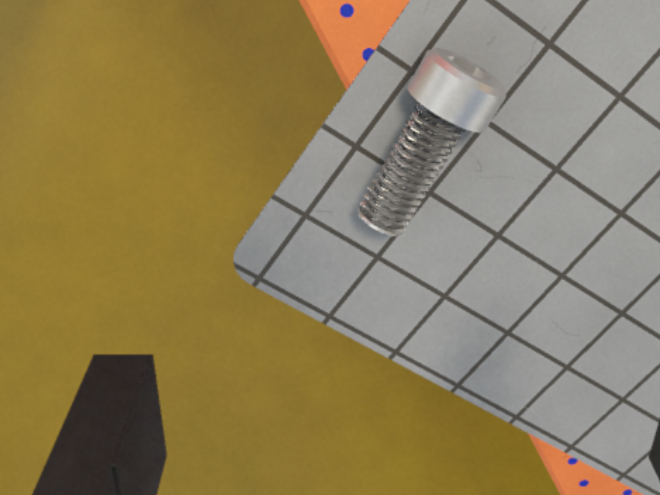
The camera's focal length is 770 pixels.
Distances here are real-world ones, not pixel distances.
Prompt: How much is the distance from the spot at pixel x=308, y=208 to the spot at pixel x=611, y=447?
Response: 0.155 meters

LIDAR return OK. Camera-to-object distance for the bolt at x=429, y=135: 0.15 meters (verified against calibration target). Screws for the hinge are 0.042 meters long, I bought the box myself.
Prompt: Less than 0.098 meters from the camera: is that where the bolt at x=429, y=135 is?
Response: no

